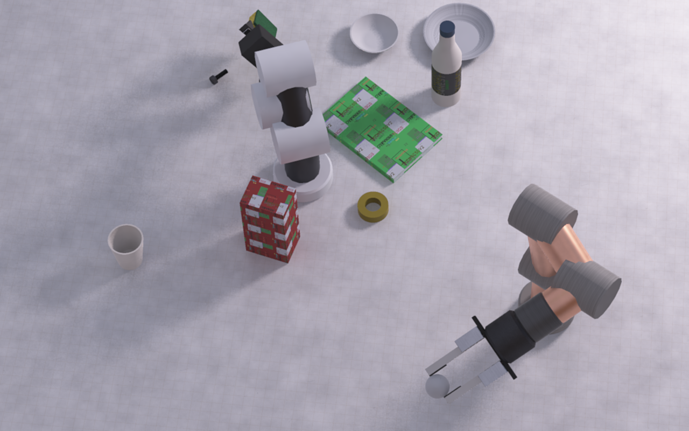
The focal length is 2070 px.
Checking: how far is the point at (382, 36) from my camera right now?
4.31 m
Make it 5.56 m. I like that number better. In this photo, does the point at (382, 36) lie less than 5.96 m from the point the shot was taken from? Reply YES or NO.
YES
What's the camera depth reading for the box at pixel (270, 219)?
3.91 m
